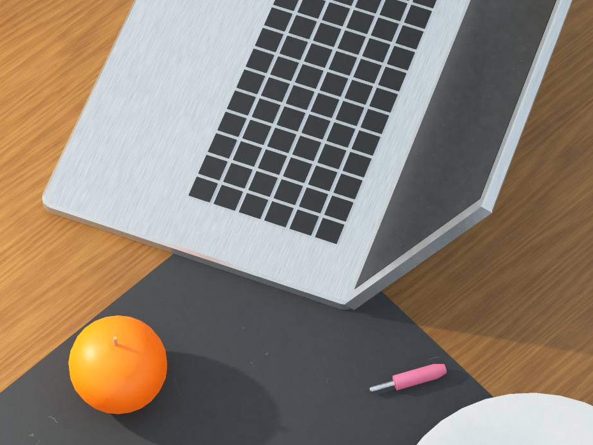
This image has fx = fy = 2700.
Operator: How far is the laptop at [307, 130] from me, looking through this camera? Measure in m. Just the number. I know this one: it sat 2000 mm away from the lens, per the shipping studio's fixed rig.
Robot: 2
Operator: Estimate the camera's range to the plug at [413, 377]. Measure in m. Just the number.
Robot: 1.91
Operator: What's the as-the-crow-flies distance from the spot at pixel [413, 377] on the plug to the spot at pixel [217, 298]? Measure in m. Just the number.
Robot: 0.16
